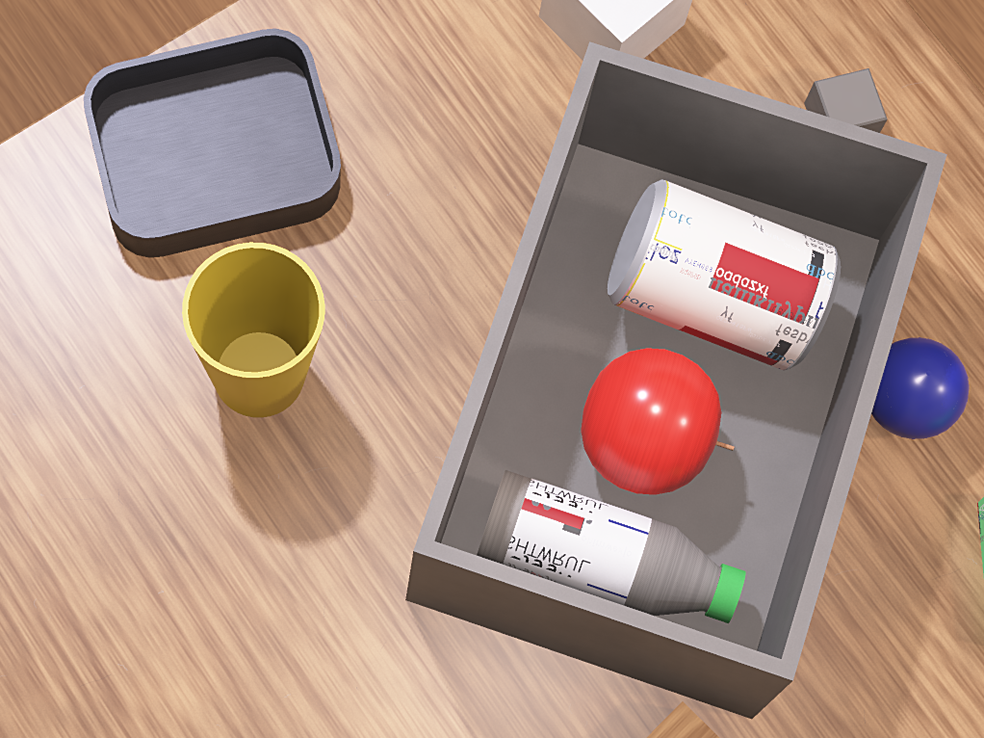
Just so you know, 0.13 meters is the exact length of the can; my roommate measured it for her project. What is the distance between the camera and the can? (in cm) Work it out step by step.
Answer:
Physical span = 13.0 cm, as given
Endpoints: (622, 235), (827, 315)
Apparent span = sqrt((827 - 622)^2 + (315 - 235)^2) = 220 px
Focal length ≈ 2400 px
Depth = focal length * physical span / apparent span = 2400 * 13.0 / 220 = 141.8 cm
